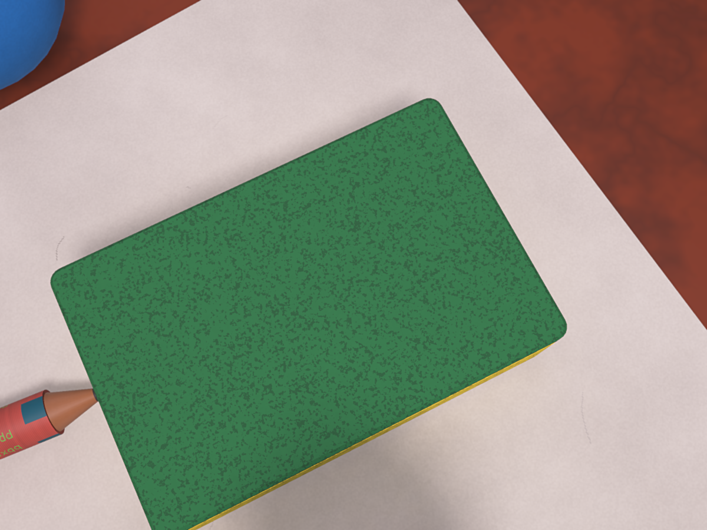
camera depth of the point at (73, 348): 23.5 cm.
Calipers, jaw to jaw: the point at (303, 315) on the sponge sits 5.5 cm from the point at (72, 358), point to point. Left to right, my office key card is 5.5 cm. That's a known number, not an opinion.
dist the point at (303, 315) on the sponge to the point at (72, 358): 5.5 cm.
